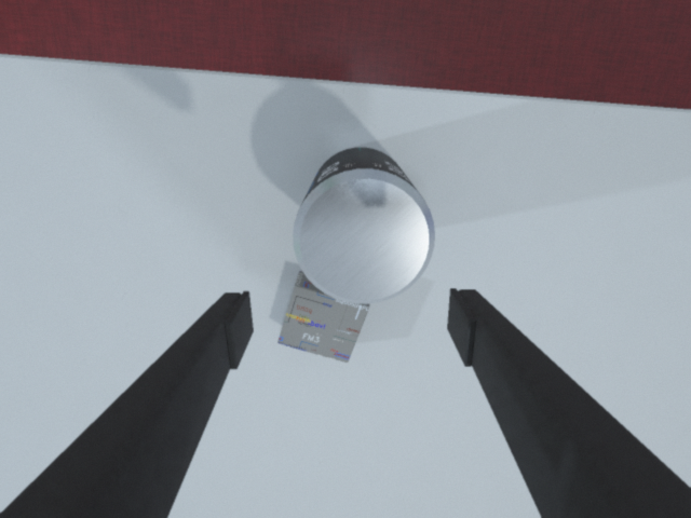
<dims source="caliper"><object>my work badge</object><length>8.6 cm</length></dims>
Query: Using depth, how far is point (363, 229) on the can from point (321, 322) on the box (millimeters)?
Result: 134 mm
